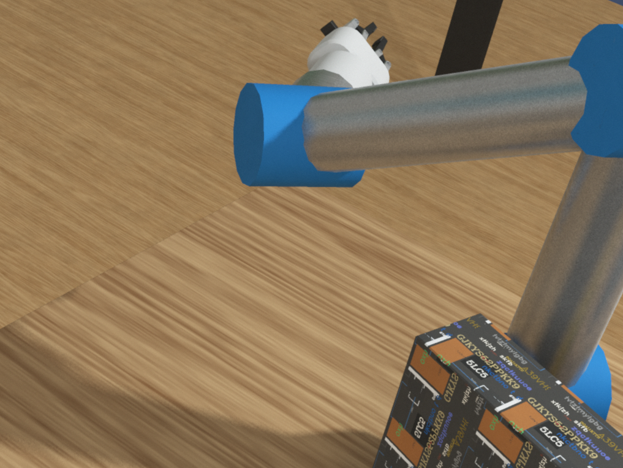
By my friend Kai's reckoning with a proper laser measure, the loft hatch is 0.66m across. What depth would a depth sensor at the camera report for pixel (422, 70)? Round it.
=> 3.93m
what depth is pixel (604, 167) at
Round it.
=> 0.68m
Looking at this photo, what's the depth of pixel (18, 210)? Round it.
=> 2.68m
